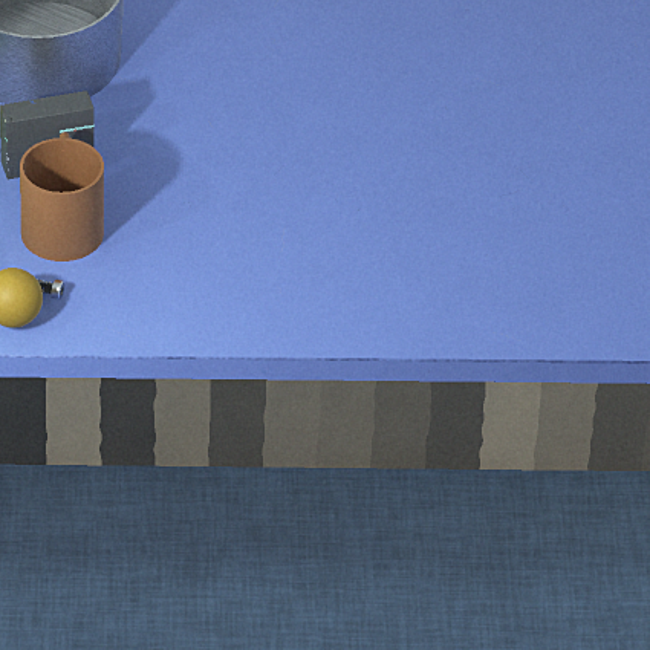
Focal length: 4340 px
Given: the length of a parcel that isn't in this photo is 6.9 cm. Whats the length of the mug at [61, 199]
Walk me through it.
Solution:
Distance ≈ 417.3 cm
Endpoints: (61, 133), (61, 260)
Size in pixels = 260 - 133 = 127 px
True size = distance · size in pixels / focal length = 417.3 · 127 / 4340 = 12.2 cm
